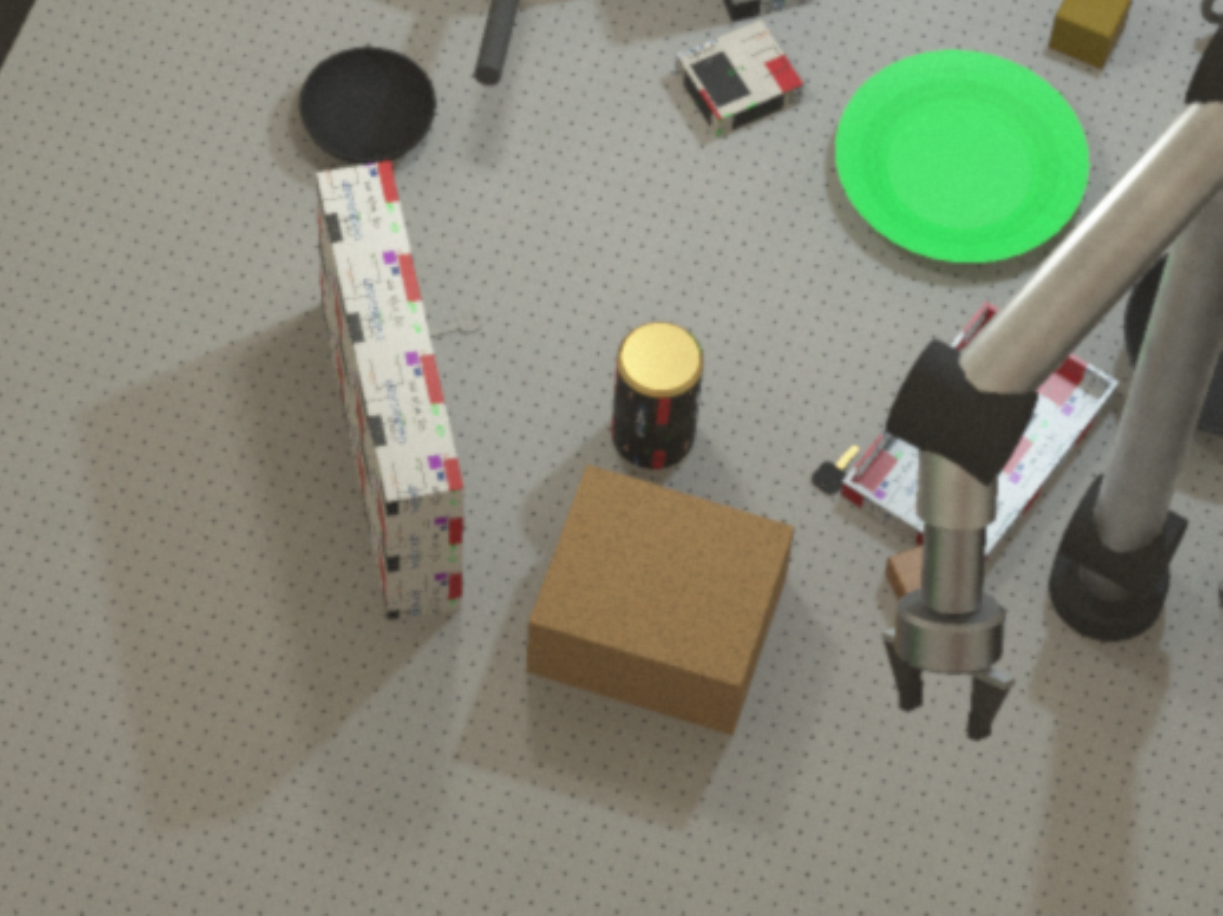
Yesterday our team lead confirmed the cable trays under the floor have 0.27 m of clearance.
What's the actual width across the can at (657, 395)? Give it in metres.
0.06
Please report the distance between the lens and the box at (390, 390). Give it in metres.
3.04
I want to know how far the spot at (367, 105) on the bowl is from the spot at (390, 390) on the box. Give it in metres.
0.42
